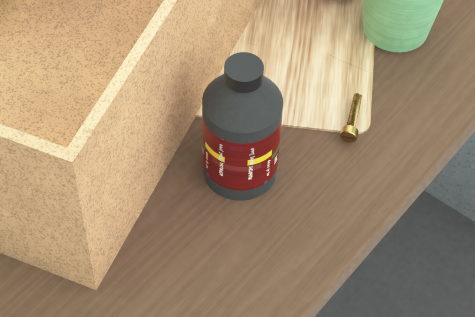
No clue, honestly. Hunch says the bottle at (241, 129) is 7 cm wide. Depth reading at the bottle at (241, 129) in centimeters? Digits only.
77
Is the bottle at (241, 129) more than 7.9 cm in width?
no
